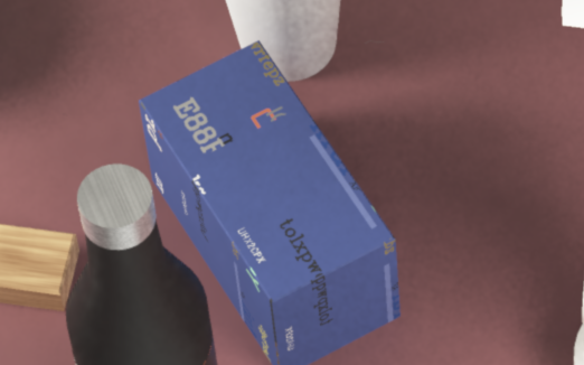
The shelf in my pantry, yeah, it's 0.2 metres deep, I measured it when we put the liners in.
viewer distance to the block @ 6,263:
1.67 metres
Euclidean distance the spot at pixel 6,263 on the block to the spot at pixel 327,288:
0.16 metres
